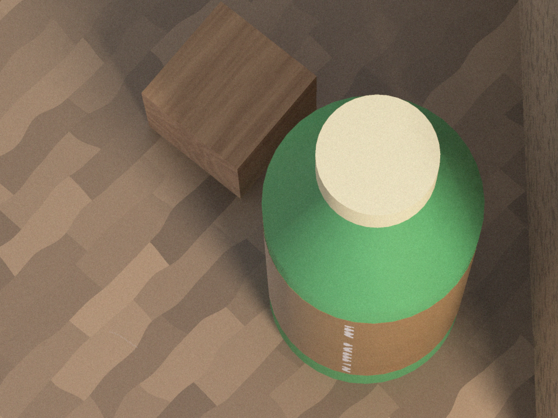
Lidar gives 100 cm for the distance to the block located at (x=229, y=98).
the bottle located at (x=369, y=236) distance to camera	84.5 cm.
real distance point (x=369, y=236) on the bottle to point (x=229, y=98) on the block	17.1 cm.
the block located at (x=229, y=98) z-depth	100 cm.
